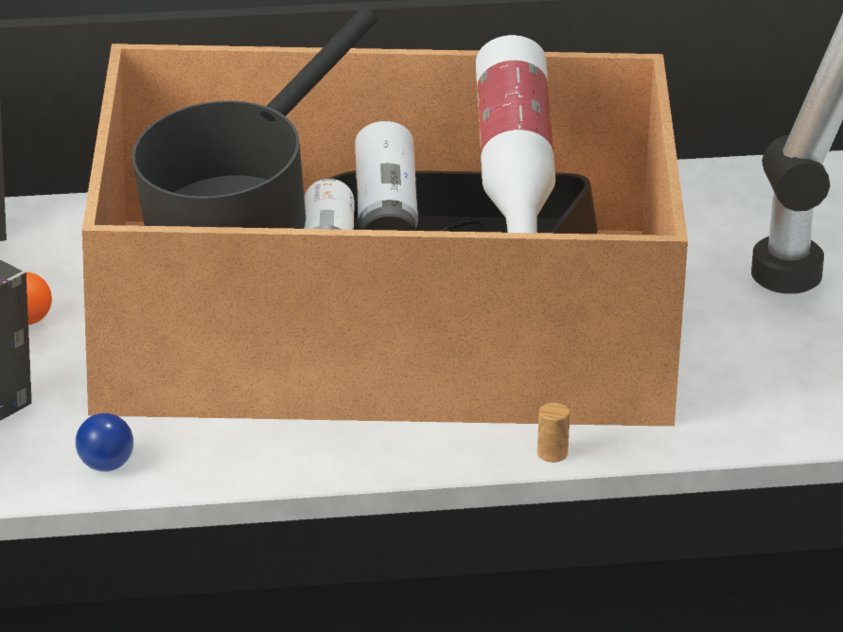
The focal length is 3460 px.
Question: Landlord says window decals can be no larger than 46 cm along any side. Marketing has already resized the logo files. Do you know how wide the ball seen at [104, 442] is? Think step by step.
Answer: Distance from the camera: about 342.7 cm
Edges: (83, 463), (125, 421)
Size in pixels = sqrt((125 - 83)^2 + (463 - 421)^2) = 59 px
Real size = distance from the camera * size in pixels / focal length = 342.7 * 59 / 3460 = 5.8 cm
